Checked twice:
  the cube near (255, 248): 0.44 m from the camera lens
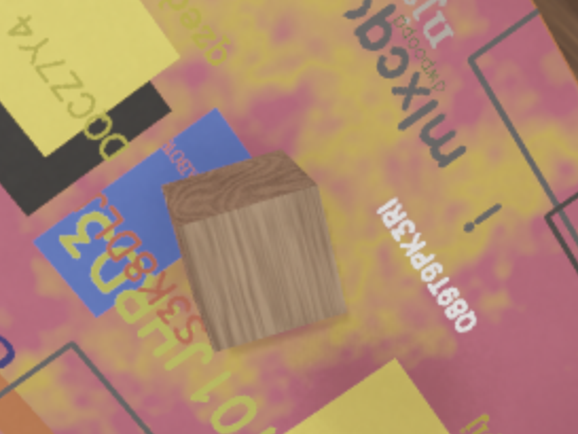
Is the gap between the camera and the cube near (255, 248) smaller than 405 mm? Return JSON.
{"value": false}

